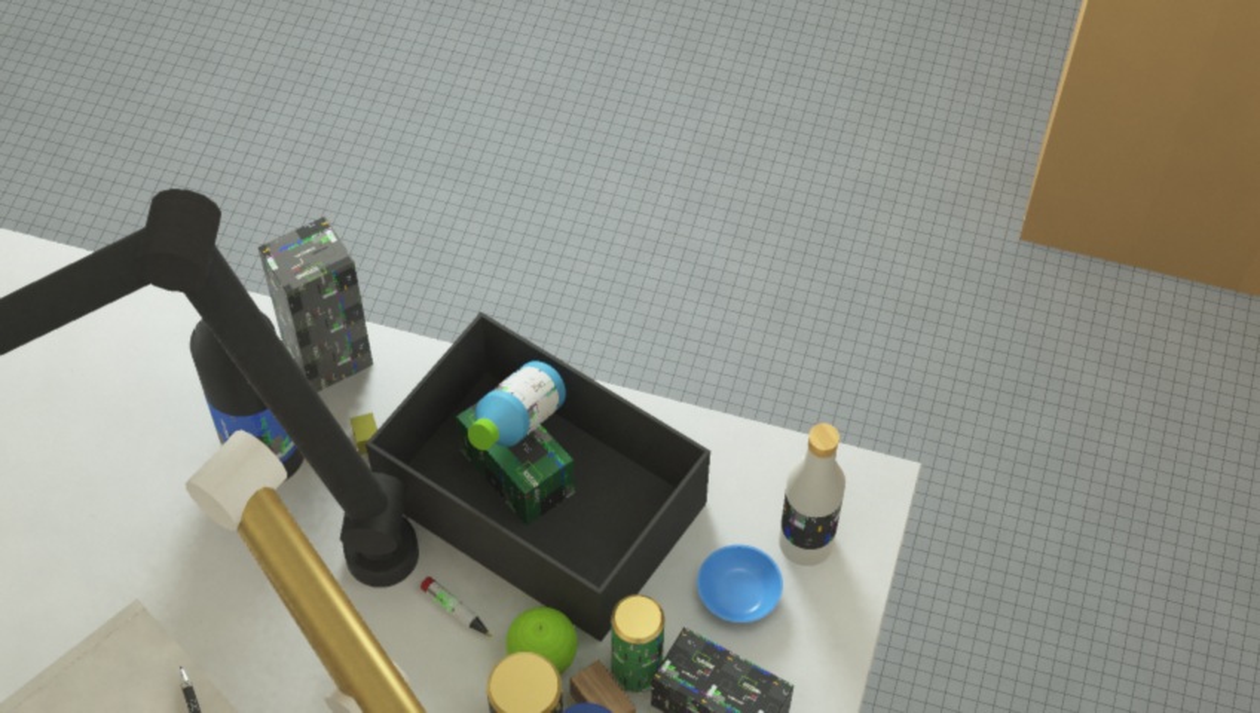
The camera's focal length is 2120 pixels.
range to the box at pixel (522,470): 7.3 feet
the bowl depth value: 7.4 feet
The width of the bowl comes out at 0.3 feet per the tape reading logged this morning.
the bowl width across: 0.3 feet
